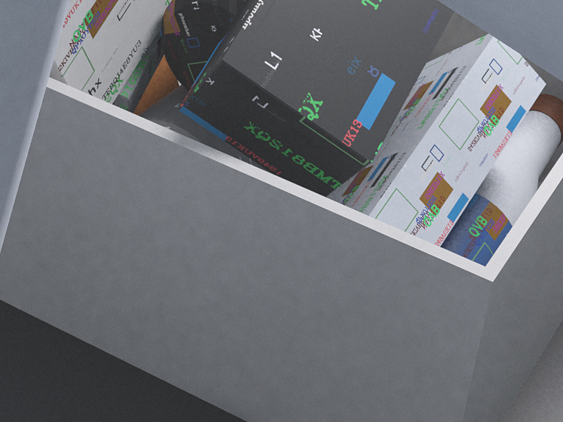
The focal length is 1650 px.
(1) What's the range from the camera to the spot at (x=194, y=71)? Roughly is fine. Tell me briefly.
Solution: Somewhere near 85 centimetres.
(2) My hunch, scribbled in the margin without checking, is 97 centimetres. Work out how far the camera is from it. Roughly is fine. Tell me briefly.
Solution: Estimated at 85 centimetres.
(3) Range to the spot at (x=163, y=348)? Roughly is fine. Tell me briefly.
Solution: Maybe 85 centimetres.
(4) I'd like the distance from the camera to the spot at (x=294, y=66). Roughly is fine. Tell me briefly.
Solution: 74 centimetres.
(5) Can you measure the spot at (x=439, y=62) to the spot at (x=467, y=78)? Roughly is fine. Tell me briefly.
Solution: Approximately 5 centimetres.
